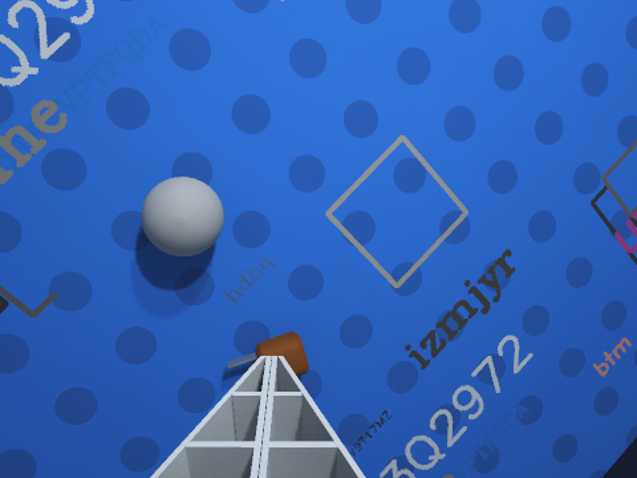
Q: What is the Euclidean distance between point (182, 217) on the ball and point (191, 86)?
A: Around 0.077m
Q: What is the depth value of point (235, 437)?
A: Around 0.129m
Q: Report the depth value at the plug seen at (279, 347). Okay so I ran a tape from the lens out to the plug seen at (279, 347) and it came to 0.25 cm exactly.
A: Roughly 0.246m. The 0.25 cm figure must have the wrong number or unit.
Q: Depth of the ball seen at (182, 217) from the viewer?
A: Around 0.205m
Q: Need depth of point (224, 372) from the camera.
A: Around 0.259m
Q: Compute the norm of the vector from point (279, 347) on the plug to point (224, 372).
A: Around 0.039m
